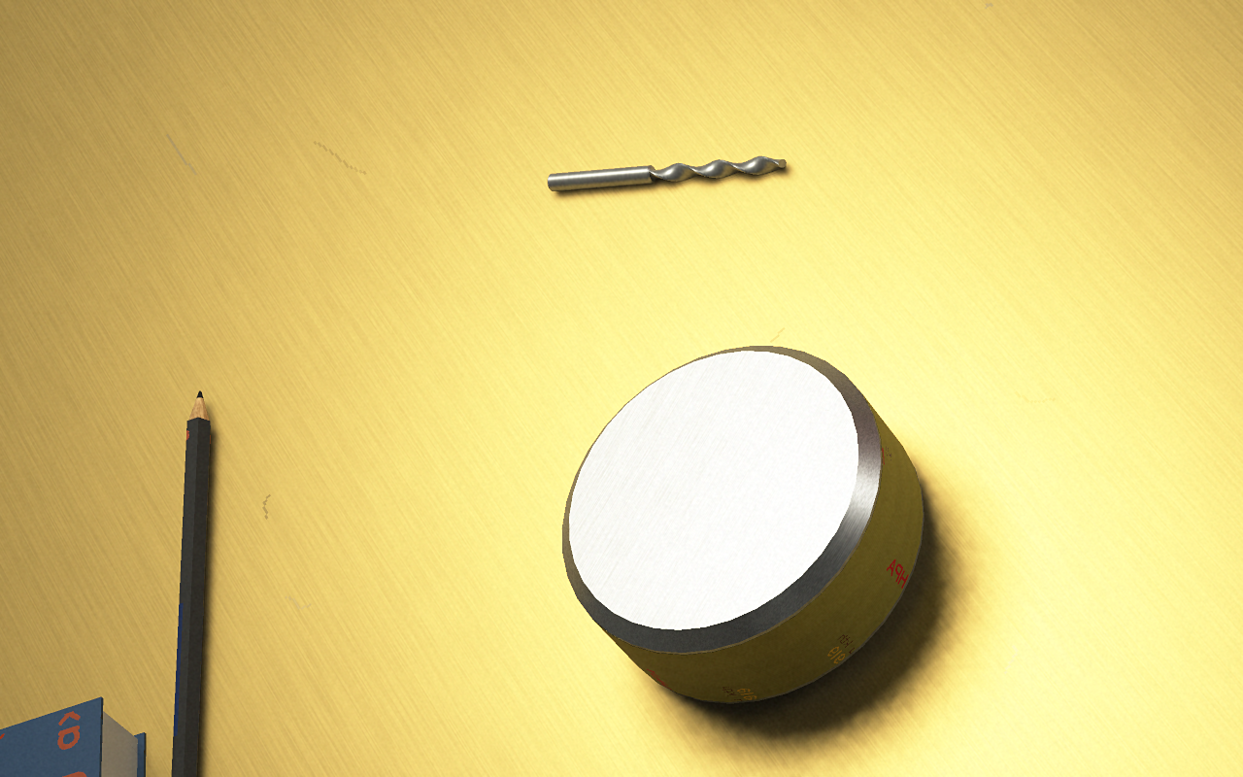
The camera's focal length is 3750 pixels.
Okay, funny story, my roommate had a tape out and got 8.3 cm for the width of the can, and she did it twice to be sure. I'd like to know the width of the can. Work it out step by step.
Real span ≈ 8.3 cm (your figure)
There's nothing to calculate: the width is 8.3 cm.
